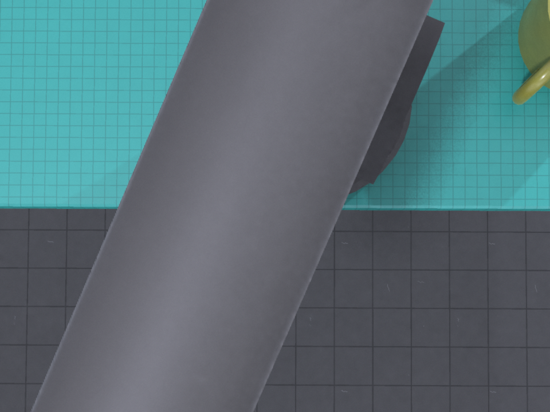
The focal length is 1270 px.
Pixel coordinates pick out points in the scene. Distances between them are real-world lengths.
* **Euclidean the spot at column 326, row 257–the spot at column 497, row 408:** 33.4 centimetres.
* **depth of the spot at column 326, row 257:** 187.4 centimetres.
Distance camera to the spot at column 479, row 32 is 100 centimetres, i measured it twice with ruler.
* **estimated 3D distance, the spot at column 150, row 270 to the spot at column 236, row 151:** 5.8 centimetres.
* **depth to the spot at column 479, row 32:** 100 centimetres.
